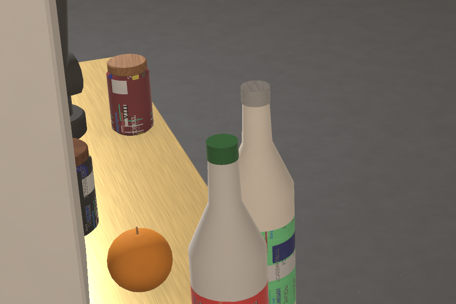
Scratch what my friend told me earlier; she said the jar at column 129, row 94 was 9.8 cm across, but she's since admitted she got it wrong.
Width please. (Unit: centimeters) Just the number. 6.7
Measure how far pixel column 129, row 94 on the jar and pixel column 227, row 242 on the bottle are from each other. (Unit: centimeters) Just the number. 69.3
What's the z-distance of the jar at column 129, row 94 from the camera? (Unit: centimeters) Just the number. 160.4
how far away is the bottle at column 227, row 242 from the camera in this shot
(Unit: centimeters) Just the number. 95.1
